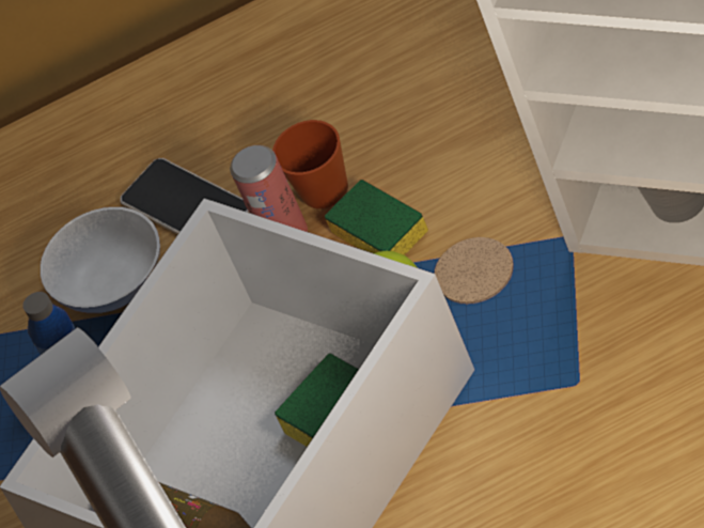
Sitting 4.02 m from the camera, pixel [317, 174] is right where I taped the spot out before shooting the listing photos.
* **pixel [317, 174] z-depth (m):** 4.02
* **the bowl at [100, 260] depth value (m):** 4.12
